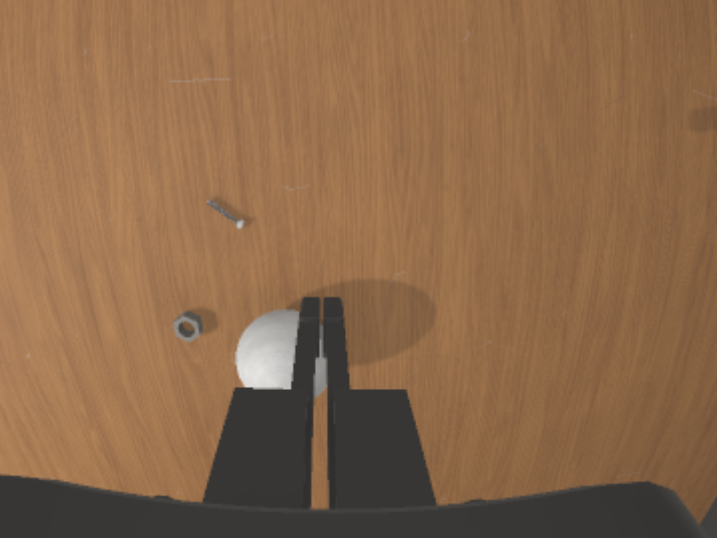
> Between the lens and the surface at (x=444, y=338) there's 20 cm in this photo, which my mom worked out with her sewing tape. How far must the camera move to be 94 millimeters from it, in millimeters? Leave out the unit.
106
